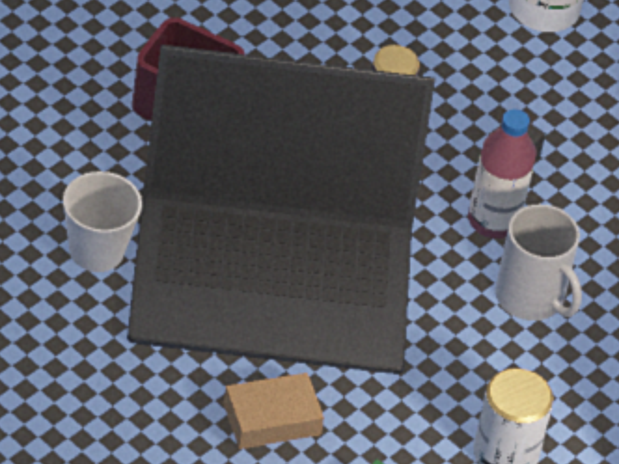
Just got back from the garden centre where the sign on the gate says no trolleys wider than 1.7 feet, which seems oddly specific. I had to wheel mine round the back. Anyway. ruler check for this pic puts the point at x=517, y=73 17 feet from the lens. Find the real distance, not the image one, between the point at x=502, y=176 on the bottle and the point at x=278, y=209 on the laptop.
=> 0.8 feet
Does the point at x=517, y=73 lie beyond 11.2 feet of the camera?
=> yep
